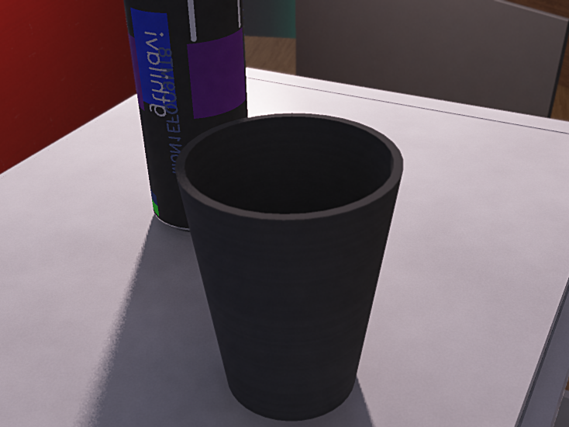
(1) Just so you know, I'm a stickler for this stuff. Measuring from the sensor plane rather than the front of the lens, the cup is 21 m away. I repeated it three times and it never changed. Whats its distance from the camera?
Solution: That 21 m doesn't fit this picture. I'd estimate 21.2 centimeters.
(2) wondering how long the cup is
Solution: ~10.7 centimeters
